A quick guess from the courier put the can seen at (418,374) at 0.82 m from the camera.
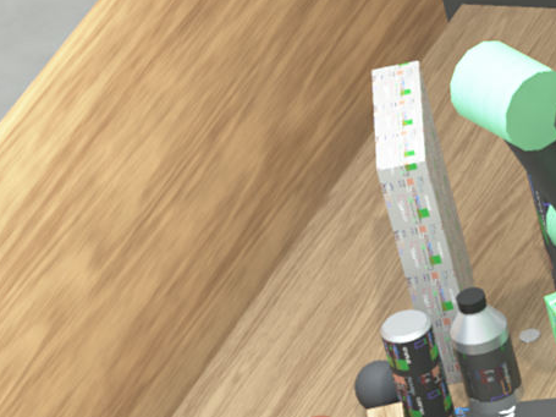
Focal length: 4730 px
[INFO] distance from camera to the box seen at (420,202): 4.81 m
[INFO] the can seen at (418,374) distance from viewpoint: 4.82 m
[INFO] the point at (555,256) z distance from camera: 4.94 m
